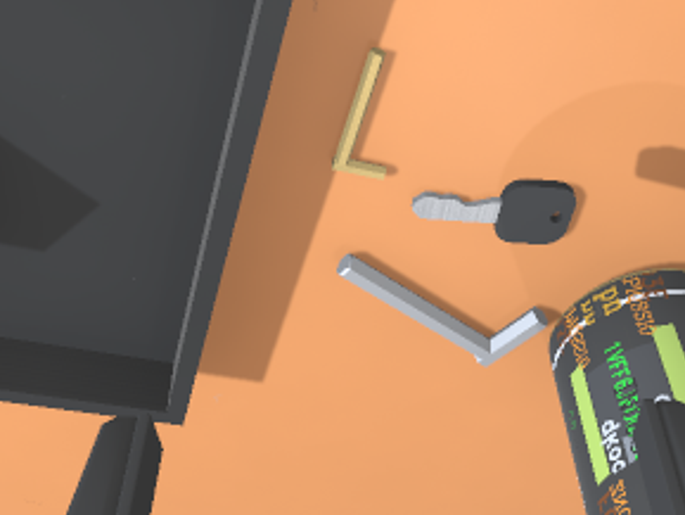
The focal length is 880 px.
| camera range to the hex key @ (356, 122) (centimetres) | 24 |
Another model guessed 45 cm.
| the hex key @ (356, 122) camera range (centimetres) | 24 |
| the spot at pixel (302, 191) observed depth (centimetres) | 26 |
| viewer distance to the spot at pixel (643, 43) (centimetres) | 23 |
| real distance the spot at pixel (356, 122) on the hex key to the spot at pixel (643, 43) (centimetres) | 8 |
